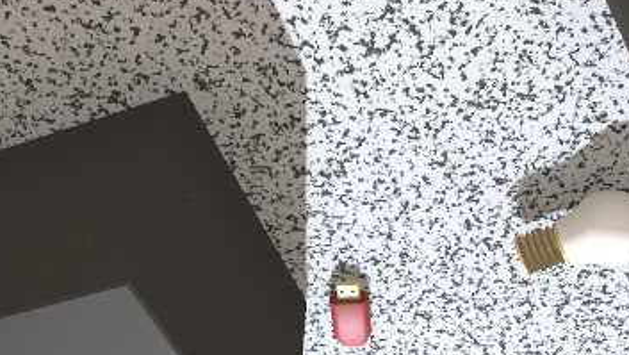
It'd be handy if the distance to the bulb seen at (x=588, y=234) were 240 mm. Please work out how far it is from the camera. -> 270 mm
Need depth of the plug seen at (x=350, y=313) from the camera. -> 315 mm
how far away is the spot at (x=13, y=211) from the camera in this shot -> 250 mm
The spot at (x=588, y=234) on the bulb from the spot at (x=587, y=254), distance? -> 7 mm
